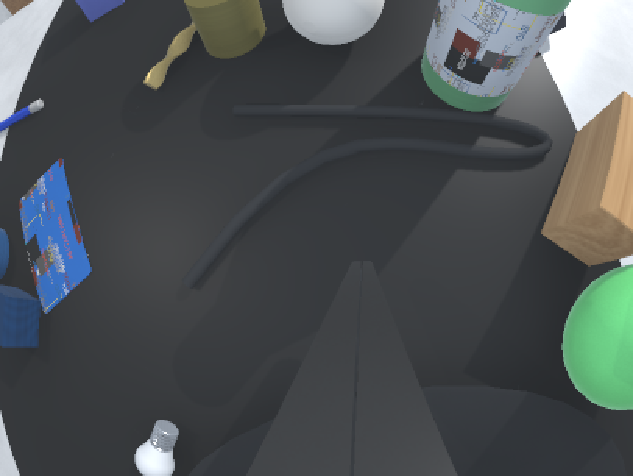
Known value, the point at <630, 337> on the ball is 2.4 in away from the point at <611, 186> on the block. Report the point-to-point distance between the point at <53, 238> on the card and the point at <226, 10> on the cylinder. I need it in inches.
6.7 in
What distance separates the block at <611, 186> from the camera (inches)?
3.7 in
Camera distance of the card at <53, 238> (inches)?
6.6 in
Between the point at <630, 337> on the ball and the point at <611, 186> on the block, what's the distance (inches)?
2.4 in
